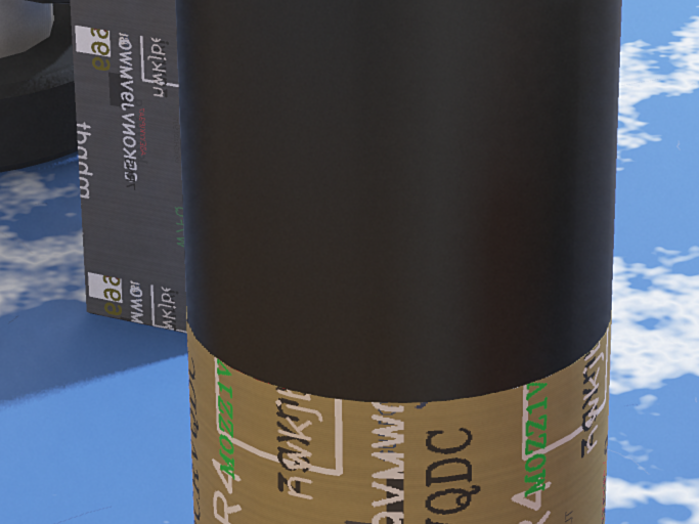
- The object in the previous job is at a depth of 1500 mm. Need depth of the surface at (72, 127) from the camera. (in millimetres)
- 1035 mm
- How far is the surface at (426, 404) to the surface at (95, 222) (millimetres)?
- 391 mm
